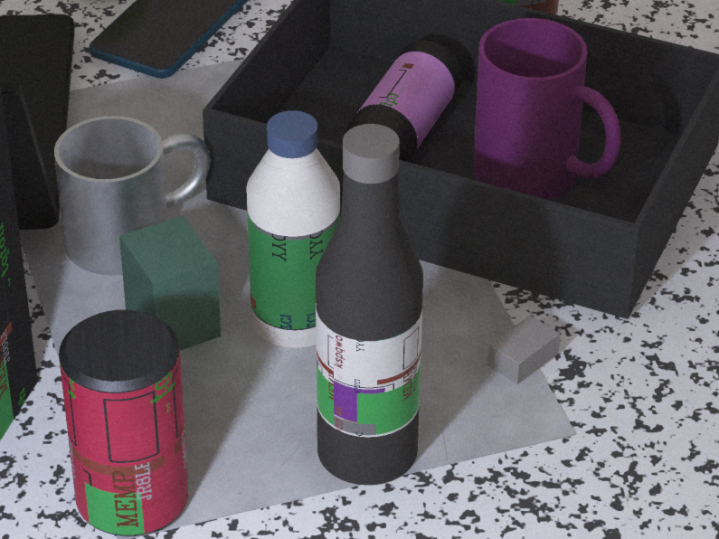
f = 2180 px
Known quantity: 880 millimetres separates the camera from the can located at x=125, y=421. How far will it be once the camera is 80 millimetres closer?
800 millimetres
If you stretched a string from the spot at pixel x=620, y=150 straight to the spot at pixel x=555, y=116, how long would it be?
79 millimetres
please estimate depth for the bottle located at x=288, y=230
972 millimetres
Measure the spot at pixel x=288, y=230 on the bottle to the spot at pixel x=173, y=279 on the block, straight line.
59 millimetres
